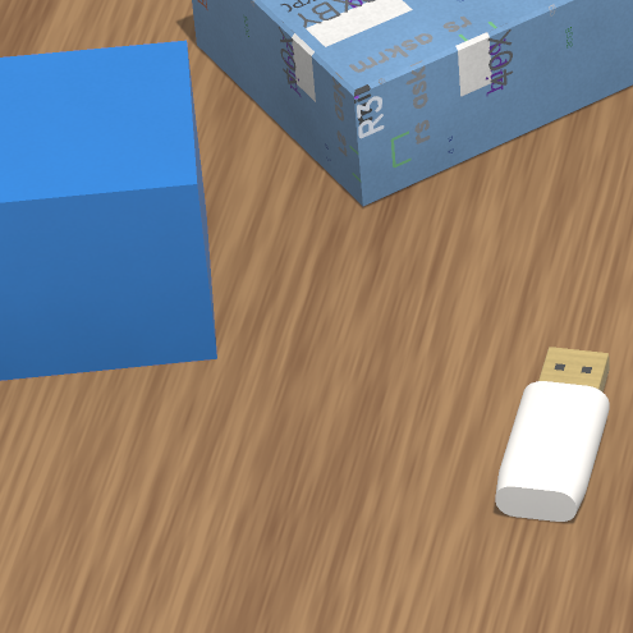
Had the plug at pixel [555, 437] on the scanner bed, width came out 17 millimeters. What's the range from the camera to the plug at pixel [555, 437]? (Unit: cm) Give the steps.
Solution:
True size ≈ 1.7 cm (from the question)
Edges: (514, 421), (599, 446)
Size in pixels = sqrt((599 - 514)^2 + (446 - 421)^2) = 89 px
Focal length ≈ 4320 px
Distance = focal length * true size / size in pixels = 4320 * 1.7 / 89 = 82.5 cm
